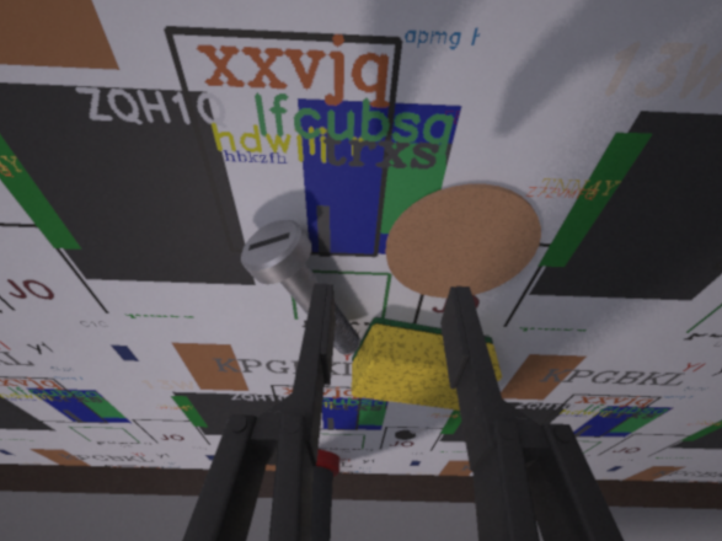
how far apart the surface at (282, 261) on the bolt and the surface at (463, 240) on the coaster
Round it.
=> That's roughly 11 cm.
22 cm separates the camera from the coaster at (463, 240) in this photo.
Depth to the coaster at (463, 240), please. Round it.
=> It's 22 cm away.
